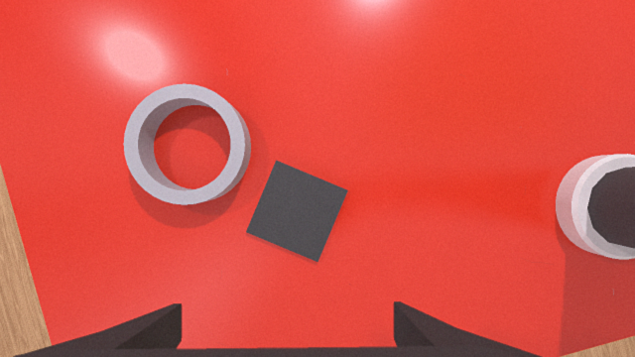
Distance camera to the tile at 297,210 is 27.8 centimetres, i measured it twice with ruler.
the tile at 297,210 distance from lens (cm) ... 27.8
